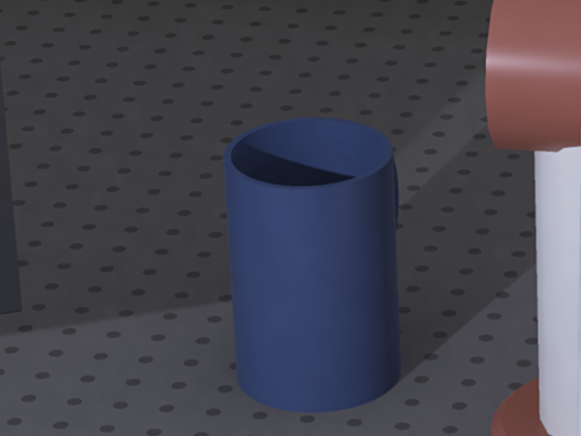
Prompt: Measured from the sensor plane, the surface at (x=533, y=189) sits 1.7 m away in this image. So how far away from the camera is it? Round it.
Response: It's 1.7 m, as stated.

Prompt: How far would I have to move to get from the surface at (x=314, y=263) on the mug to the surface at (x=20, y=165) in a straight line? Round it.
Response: I get 0.3 m.

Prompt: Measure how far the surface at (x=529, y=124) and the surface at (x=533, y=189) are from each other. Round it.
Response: It comes to 0.4 m.

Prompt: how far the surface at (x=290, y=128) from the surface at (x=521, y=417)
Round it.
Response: Straight line: 0.2 m.

